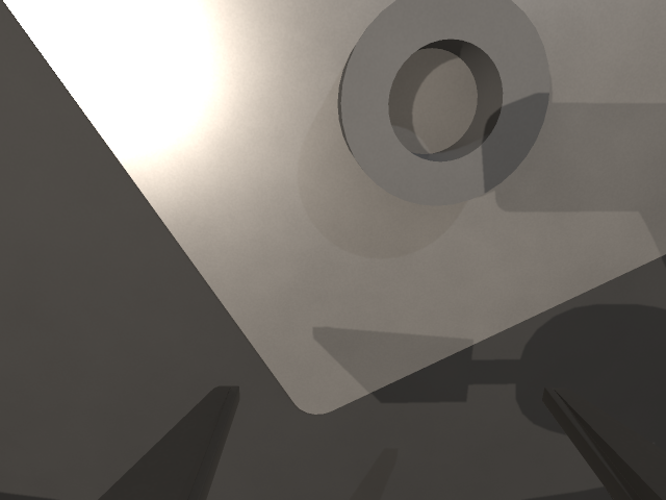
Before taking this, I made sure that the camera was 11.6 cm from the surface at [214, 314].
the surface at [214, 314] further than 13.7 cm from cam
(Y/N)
N
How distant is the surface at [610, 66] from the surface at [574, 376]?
8.9 cm
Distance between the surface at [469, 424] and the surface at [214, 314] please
Straight line: 8.9 cm.
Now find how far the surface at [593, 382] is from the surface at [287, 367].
I get 9.6 cm.
